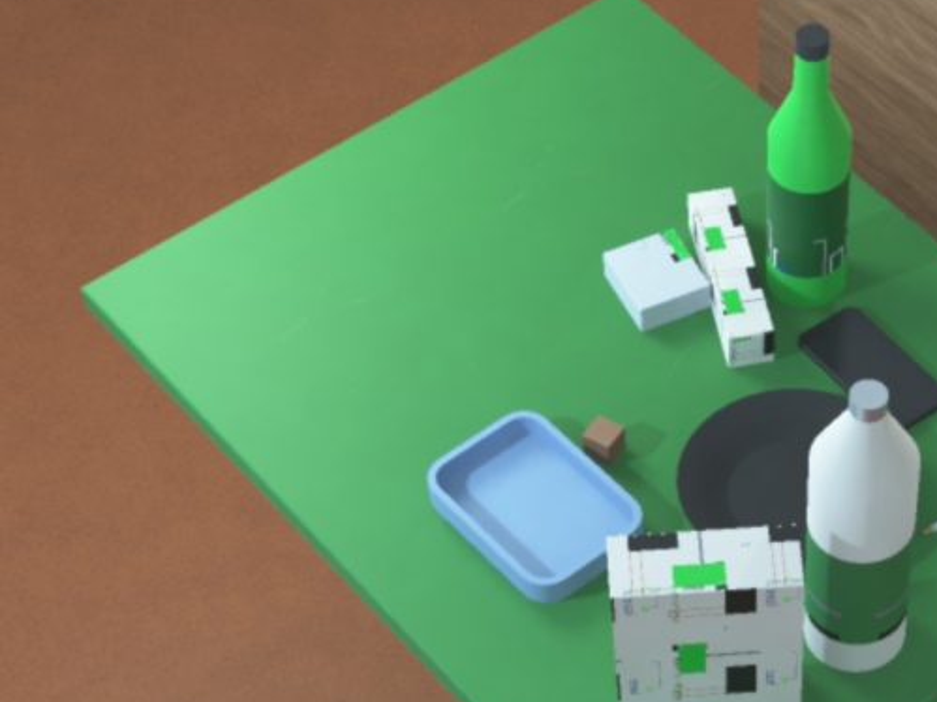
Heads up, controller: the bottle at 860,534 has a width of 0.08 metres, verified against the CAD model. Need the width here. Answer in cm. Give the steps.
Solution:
True size: about 8.0 cm (your figure)
No estimate is needed, so the answer is 8.0 cm.
